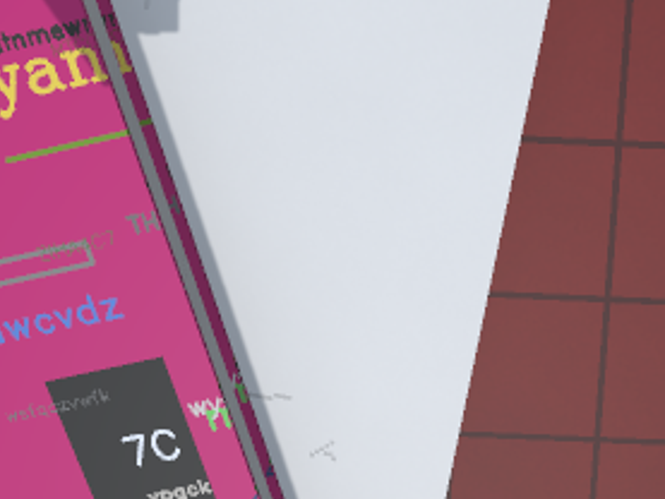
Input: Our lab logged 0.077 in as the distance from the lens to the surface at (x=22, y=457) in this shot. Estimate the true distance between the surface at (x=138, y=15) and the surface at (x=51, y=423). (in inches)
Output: Approximately 2.2 in
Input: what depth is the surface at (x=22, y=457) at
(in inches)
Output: About 6.5 in, going by the photo. Is 0.077 in a typo?
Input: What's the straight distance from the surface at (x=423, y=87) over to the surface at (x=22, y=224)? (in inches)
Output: Approximately 2.2 in
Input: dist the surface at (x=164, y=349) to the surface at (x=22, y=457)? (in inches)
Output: Approximately 1.1 in
